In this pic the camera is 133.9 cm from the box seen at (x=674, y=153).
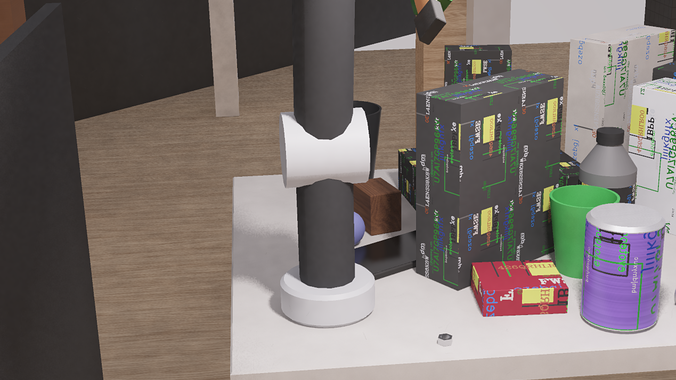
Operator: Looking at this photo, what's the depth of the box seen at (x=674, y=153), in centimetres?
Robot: It's 133.9 cm away.
